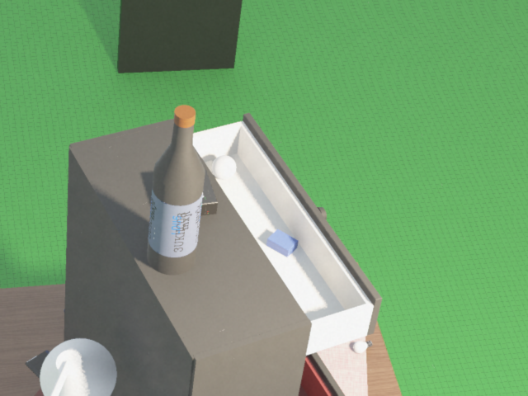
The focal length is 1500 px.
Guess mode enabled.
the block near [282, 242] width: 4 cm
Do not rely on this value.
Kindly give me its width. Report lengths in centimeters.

The width of the block near [282, 242] is 5 cm.

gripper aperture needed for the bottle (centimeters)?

The width across the bottle works out to 7 cm.

